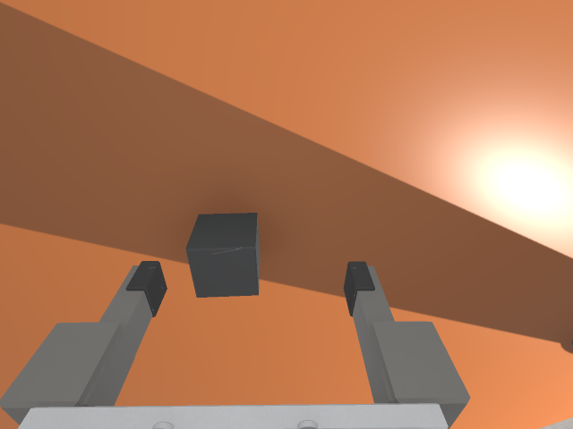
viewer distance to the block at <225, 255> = 15 cm
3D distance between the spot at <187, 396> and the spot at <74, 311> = 13.7 cm
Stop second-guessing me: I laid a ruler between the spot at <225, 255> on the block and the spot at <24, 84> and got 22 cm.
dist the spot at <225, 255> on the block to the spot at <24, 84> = 22 cm
